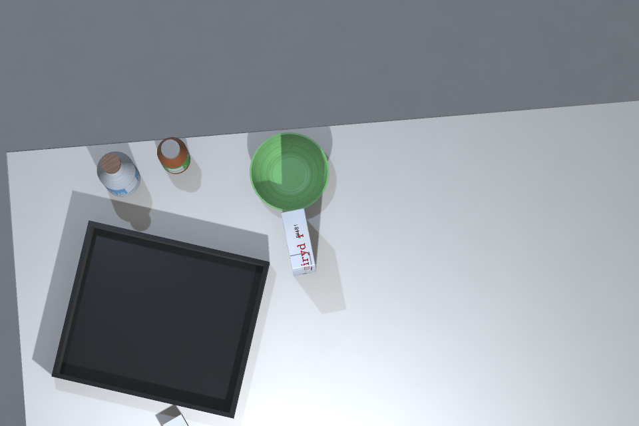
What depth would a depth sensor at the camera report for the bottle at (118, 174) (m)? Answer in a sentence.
The z-distance from the camera to the bottle at (118, 174) is 3.9m.
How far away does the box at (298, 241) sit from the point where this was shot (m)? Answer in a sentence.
Along the camera's viewing axis, the box at (298, 241) is 3.9m out.
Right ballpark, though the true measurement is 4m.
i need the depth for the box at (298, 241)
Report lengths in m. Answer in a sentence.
The scene depth at the box at (298, 241) is 4m.
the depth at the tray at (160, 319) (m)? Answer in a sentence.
Measured from the camera, the tray at (160, 319) is 4.2m away.
